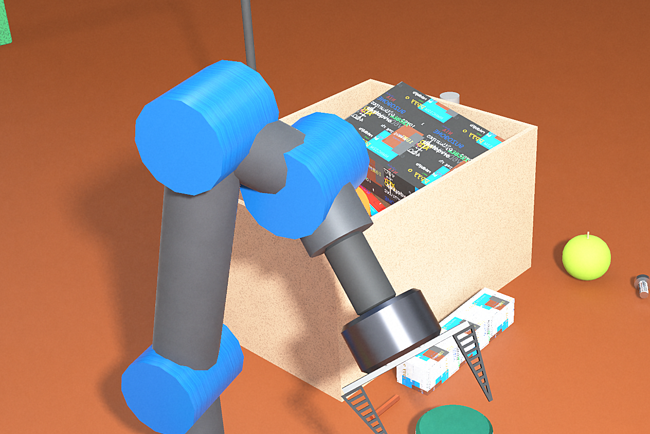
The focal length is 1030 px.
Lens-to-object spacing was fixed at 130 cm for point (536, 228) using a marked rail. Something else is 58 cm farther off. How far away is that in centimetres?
188 cm
